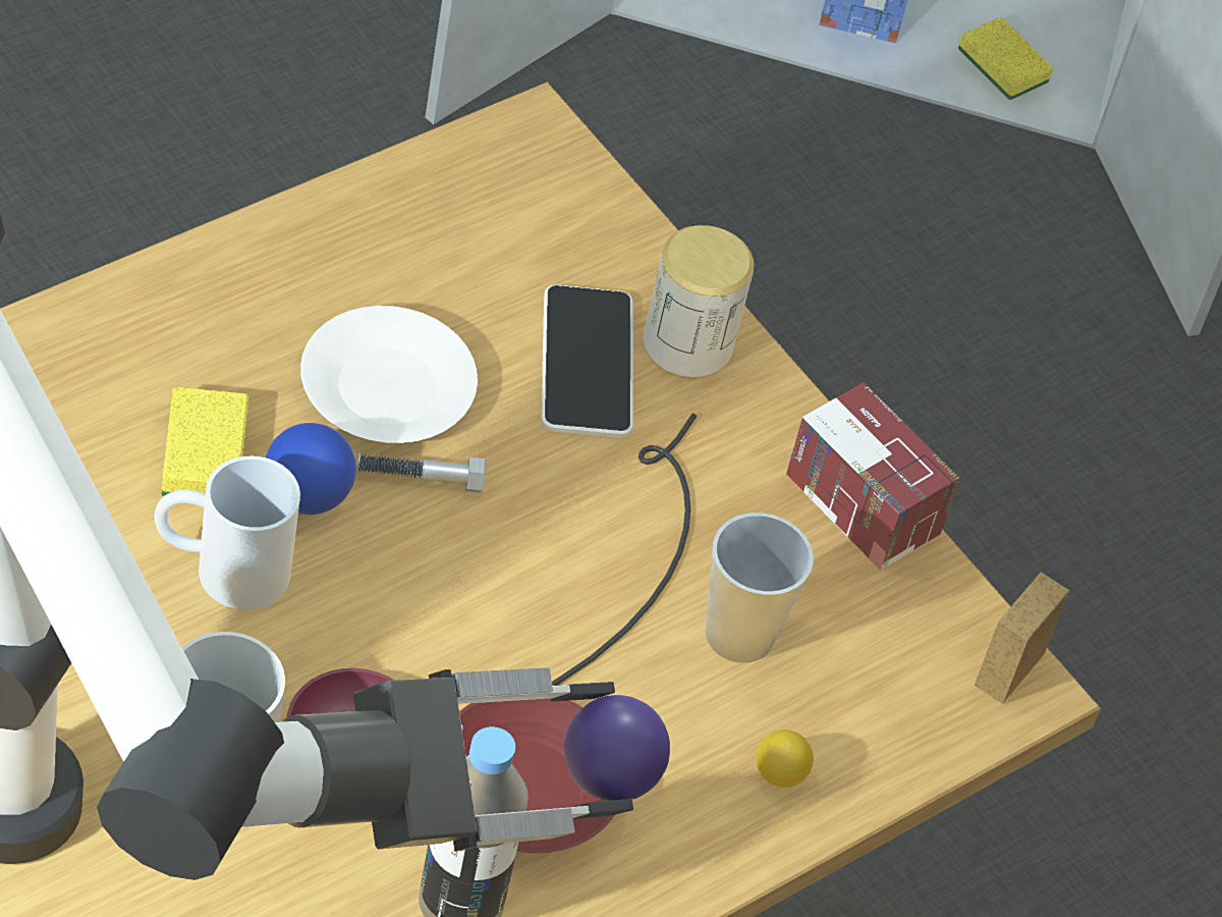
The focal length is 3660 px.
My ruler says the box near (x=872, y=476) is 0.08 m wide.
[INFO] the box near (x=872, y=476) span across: 0.08 m.
